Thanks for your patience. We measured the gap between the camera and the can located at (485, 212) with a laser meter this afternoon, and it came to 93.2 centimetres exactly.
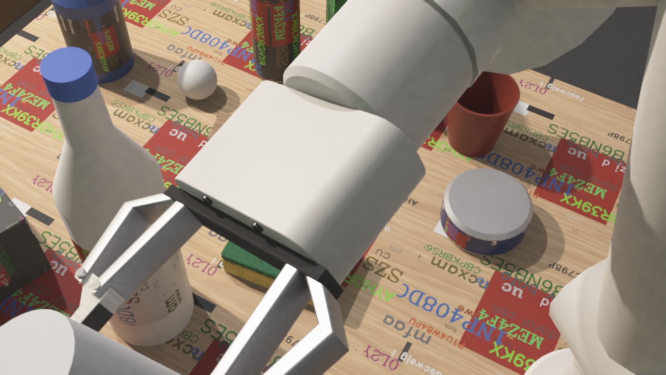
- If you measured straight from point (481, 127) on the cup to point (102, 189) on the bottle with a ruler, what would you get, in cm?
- roughly 50.6 centimetres
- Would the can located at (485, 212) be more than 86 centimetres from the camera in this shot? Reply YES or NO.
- YES
